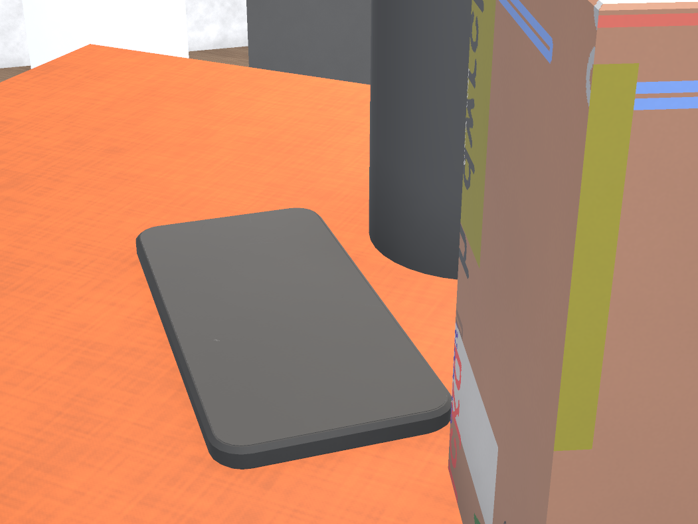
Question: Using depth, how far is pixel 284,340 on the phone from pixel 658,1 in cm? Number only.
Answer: 23

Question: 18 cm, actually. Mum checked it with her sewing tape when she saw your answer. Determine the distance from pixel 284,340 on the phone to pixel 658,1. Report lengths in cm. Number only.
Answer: 18

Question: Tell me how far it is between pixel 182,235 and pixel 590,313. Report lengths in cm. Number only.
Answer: 22

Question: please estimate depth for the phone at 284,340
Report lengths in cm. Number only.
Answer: 30

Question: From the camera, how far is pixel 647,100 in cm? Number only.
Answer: 14

